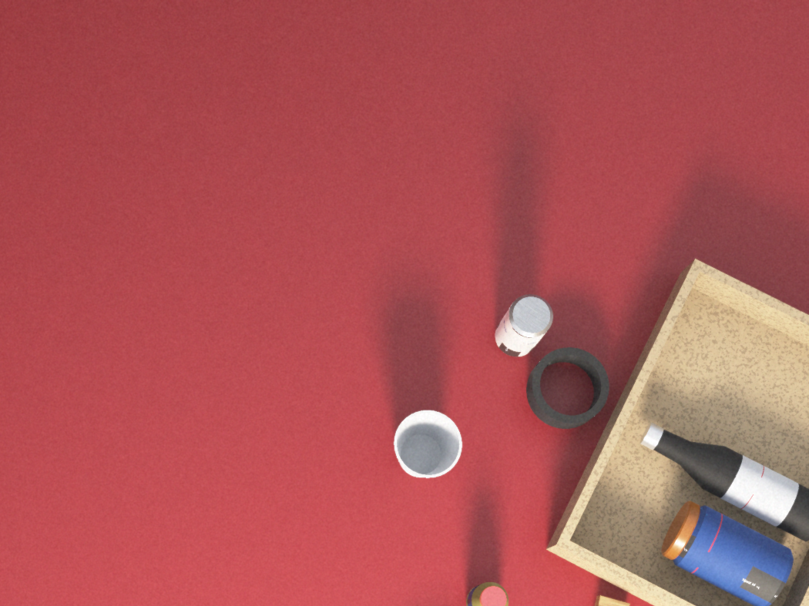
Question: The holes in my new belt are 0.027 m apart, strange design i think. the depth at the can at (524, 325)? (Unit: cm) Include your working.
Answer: Real size: about 5.0 cm
Edges: (505, 313), (541, 337)
Size in pixels = sqrt((541 - 505)^2 + (337 - 313)^2) = 43 px
Focal length: about 1660 px
Distance = focal length * real size / size in pixels = 1660 * 5.0 / 43 = 193.0 cm
